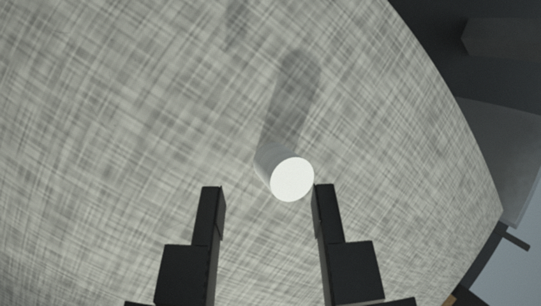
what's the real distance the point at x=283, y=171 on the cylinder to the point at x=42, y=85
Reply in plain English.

As the crow flies, the point at x=283, y=171 on the cylinder to the point at x=42, y=85 is 17 cm.

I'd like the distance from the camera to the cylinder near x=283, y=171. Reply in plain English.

The cylinder near x=283, y=171 sits 16.4 cm from the camera.

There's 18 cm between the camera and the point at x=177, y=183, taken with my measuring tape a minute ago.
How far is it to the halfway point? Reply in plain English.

That would be 9 cm.

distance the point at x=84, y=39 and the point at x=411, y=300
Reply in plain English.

The vector from the point at x=84, y=39 to the point at x=411, y=300 has a length of 21.8 cm.

